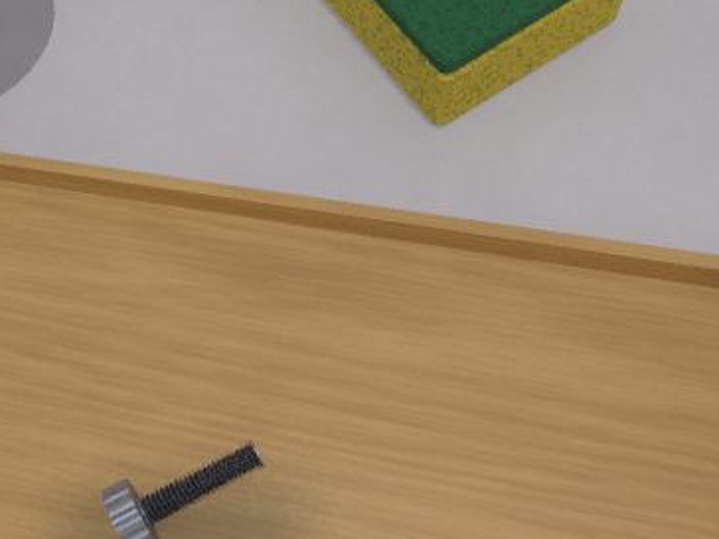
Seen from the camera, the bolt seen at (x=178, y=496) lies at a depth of 0.23 m.
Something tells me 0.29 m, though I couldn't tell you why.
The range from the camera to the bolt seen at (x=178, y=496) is 0.23 m.
